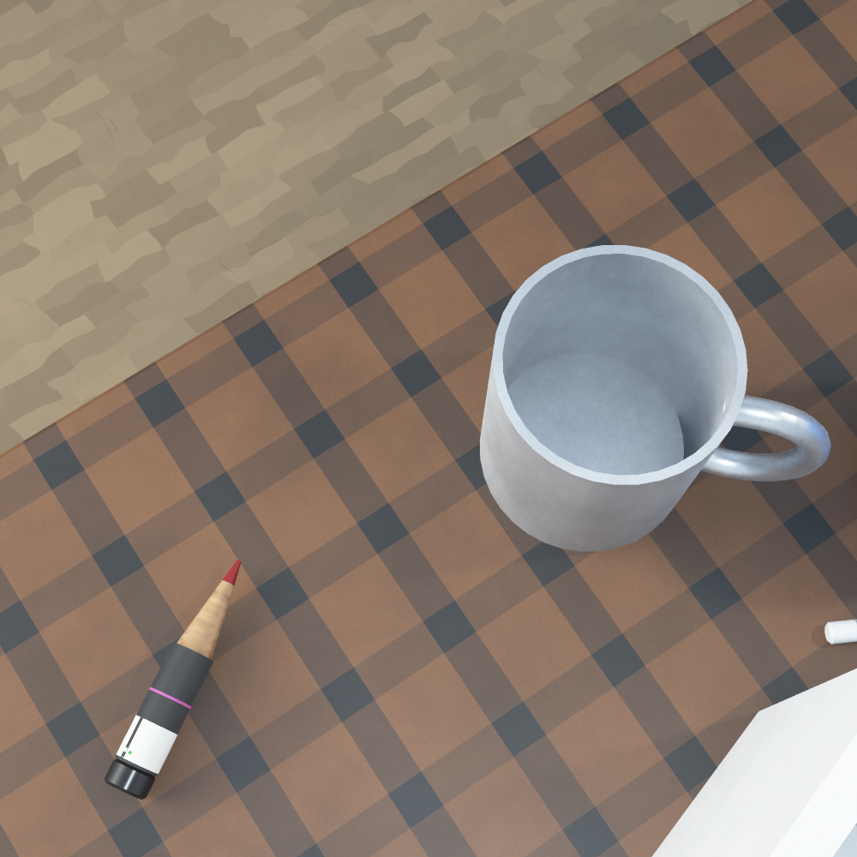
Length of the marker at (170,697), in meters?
0.087 m
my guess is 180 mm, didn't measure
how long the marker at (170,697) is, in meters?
0.087 m
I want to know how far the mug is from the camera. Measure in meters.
0.525 m
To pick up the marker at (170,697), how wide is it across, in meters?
0.015 m
